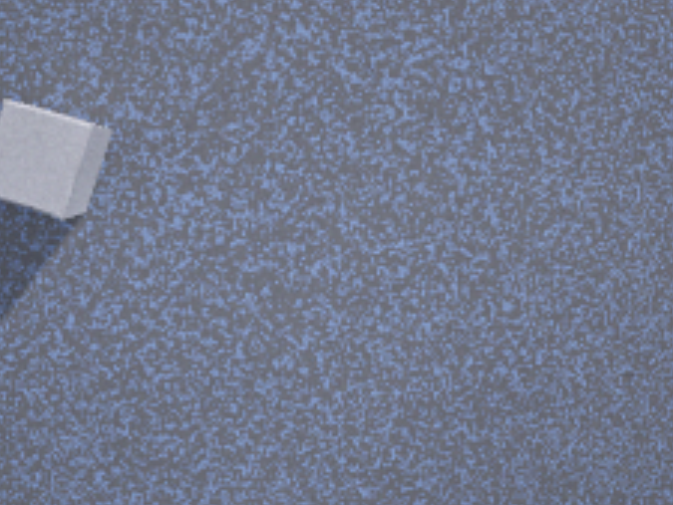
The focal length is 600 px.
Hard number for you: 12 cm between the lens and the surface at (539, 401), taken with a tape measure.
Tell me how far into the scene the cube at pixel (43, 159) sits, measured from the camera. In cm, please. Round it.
8
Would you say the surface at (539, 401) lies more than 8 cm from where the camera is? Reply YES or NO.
YES
